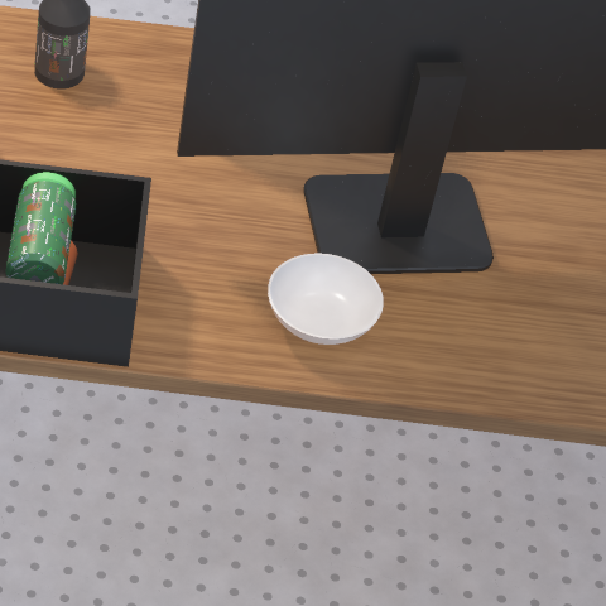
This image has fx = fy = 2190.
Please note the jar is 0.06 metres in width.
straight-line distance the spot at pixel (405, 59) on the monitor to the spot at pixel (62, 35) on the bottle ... 0.44 metres
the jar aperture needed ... 0.06 metres
